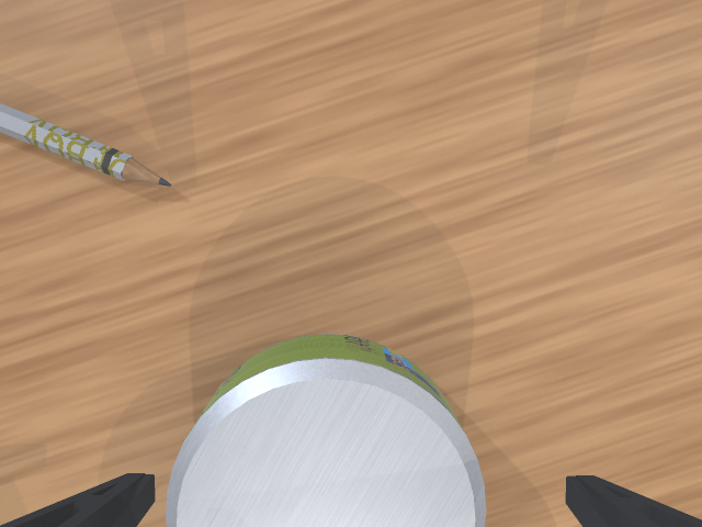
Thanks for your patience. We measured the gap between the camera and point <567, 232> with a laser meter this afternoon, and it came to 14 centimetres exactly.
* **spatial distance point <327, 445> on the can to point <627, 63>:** 12.1 centimetres
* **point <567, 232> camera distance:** 14 centimetres
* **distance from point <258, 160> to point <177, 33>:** 3.7 centimetres
